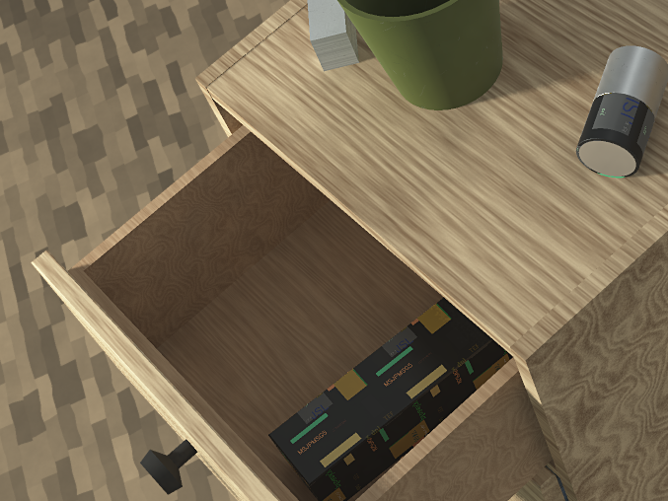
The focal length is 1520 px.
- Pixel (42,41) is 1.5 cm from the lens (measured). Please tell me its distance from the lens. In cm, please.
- It looks closer to 317.8 cm, so I'd double-check that 1.5 cm.
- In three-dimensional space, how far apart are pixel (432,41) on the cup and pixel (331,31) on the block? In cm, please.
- 9.7 cm
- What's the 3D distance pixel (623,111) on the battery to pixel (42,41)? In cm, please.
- 256 cm
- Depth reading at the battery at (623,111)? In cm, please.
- 75.8 cm
